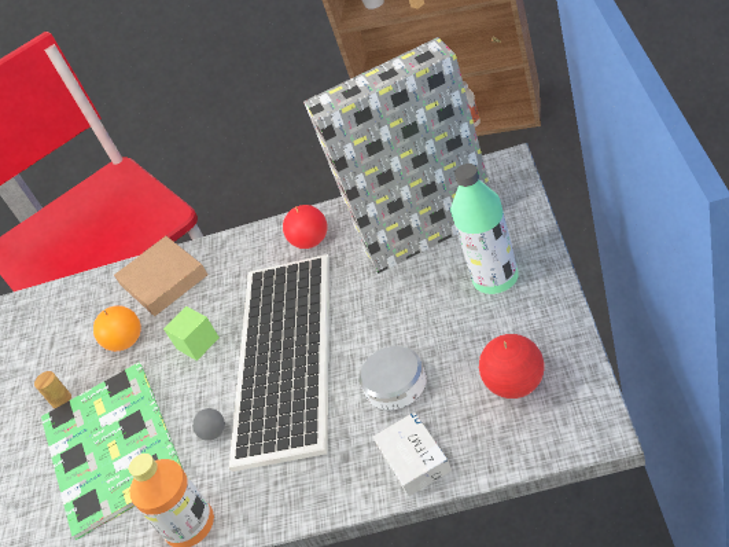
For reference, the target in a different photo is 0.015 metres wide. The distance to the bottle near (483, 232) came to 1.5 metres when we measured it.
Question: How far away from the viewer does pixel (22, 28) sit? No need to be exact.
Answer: 5.3 metres.

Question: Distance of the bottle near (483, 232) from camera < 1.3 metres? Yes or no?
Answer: No.

